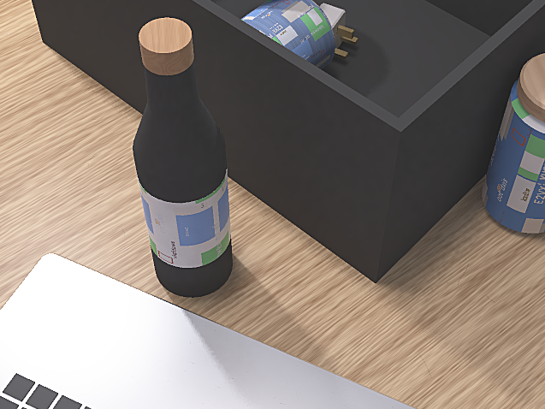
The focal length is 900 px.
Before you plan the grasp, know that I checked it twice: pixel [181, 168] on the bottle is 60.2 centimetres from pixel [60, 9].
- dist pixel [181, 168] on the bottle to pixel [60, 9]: 60.2 centimetres.
